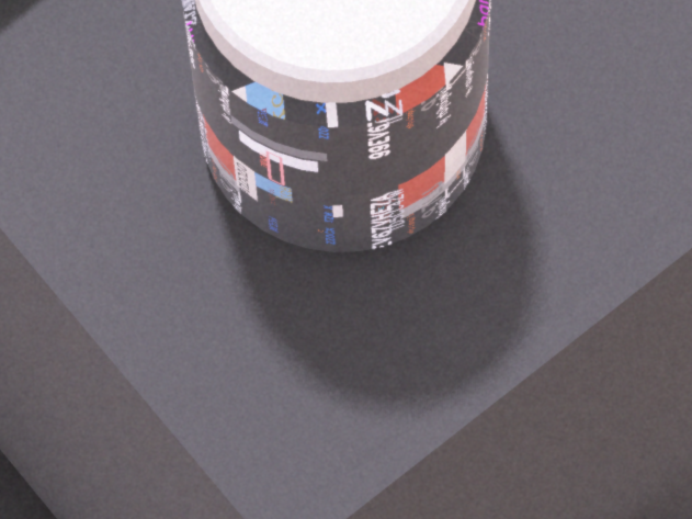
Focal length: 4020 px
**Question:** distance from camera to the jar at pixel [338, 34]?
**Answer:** 33.1 inches

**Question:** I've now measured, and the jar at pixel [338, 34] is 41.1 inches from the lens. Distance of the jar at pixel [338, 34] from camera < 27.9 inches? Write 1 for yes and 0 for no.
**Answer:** 0

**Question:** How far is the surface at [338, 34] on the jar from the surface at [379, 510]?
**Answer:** 6.6 inches

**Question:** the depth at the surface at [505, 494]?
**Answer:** 48.7 inches

